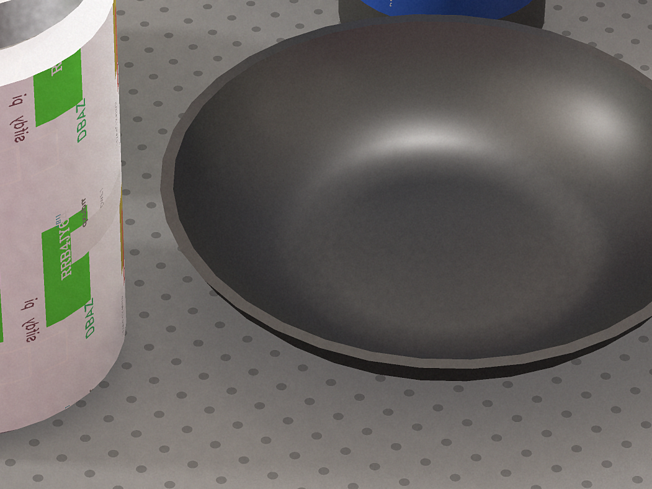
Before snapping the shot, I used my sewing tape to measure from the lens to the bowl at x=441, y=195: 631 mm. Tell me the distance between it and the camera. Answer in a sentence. The range from the camera to the bowl at x=441, y=195 is 631 mm.
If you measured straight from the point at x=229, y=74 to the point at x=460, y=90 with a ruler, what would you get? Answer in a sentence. A straight line from the point at x=229, y=74 to the point at x=460, y=90 would be 48 mm long.
